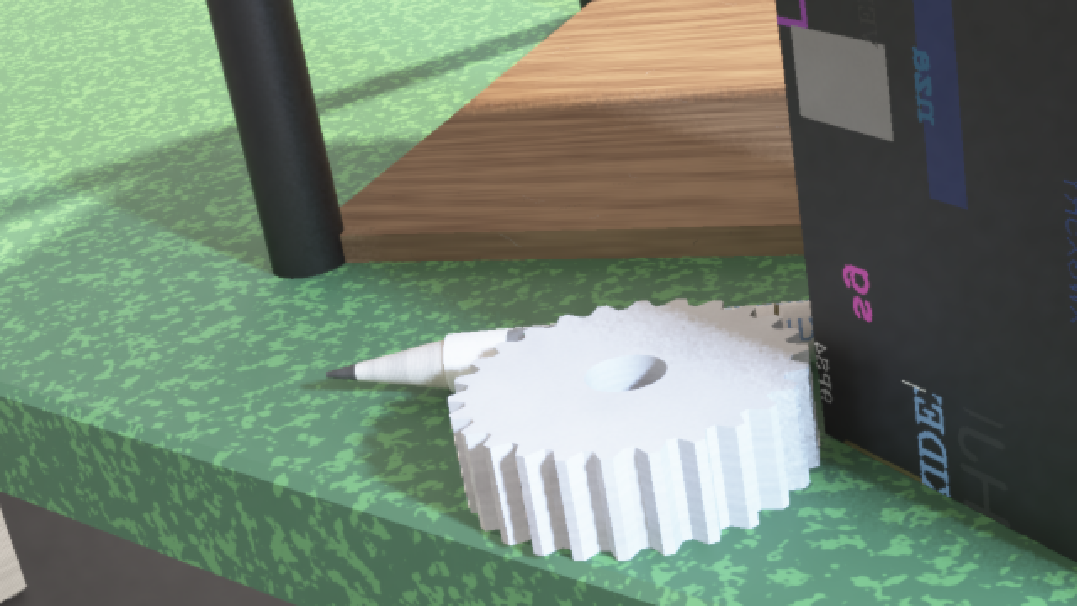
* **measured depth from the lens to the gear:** 10.4 in
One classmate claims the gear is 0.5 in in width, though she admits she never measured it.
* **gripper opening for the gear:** 2.2 in
